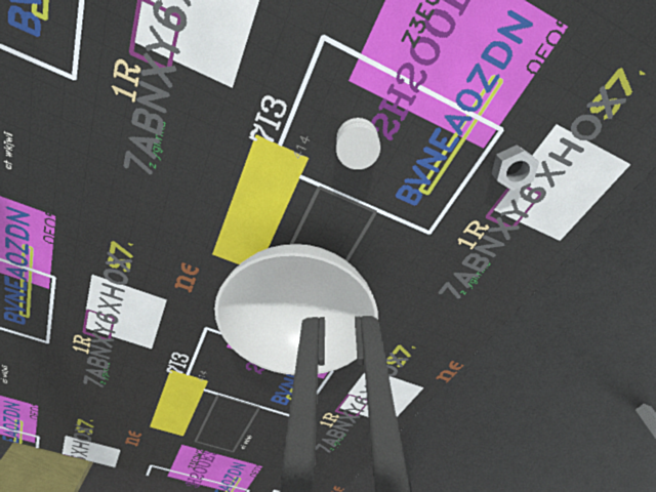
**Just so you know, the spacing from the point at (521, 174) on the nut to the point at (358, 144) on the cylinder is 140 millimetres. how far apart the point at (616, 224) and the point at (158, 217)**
It comes to 1285 millimetres.

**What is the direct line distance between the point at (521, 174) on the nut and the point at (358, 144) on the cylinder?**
It's 140 millimetres.

